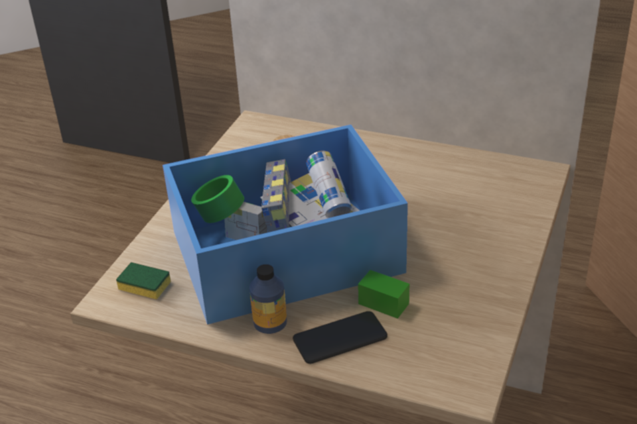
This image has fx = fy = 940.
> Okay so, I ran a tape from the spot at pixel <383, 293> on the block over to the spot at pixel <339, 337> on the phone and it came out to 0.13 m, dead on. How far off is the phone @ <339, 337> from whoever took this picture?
about 1.9 m
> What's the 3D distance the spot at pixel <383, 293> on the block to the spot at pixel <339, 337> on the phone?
0.13 m
